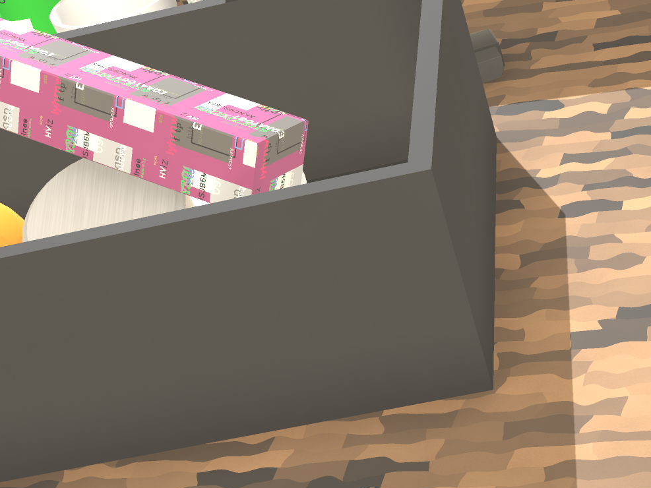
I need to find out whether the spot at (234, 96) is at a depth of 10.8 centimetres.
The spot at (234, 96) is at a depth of 108.4 centimetres.
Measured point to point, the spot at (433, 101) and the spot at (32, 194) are 33.5 centimetres apart.
